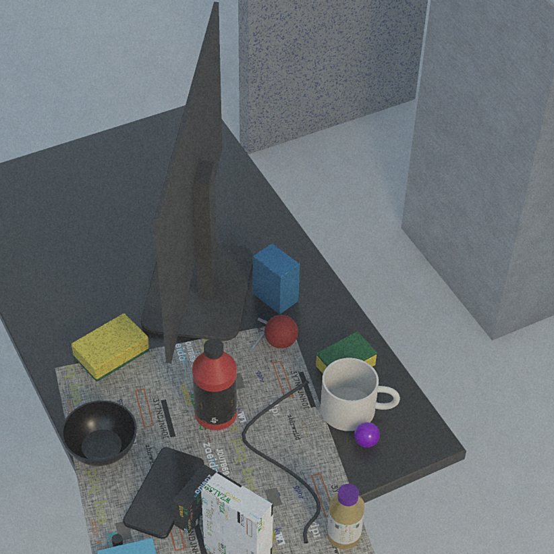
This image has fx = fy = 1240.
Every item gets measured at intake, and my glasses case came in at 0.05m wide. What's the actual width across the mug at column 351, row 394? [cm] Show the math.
Distance ≈ 197.6 cm
Edge pixels: (326, 421), (376, 371)
Size in the image = √((376 − 326)² + (421 − 371)²) = 71 px
True size = distance × size in the image / focal length = 197.6 × 71 / 1240 = 11.3 cm
